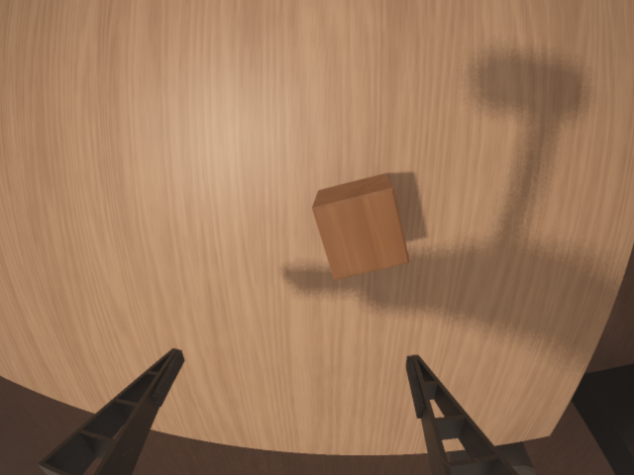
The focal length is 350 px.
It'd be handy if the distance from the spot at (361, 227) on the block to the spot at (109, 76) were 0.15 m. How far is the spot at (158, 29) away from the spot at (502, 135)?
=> About 0.211 m, straight-line.
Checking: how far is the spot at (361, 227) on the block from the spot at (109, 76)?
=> It comes to 0.182 m.
